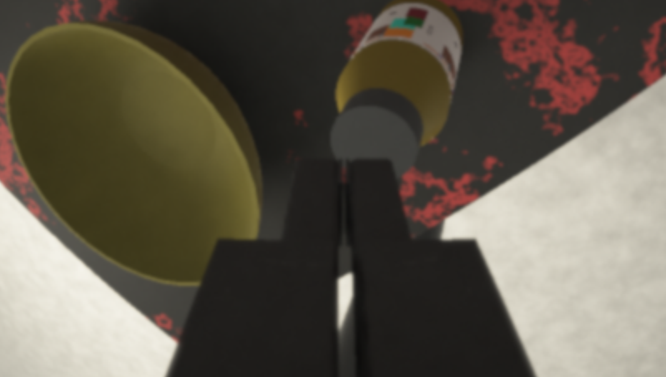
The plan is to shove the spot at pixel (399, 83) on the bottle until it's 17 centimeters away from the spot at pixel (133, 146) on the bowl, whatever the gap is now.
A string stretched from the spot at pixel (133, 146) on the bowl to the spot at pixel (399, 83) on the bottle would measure 23.6 centimeters.
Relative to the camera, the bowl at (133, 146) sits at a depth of 35.6 centimeters.
